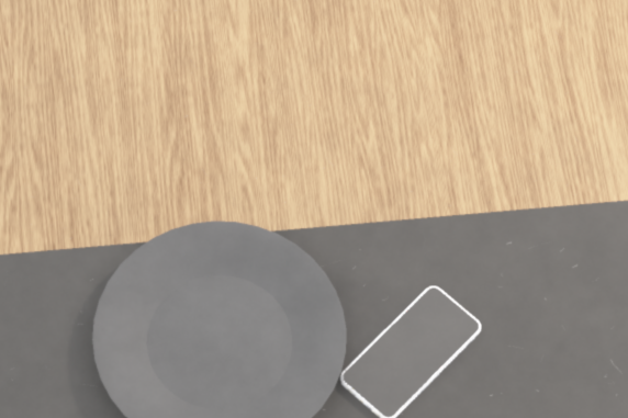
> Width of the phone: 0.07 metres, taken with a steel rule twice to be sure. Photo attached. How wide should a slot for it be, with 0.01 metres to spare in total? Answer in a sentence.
That would be 0.08 metres.
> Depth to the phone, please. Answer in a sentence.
It's 2.15 metres away.
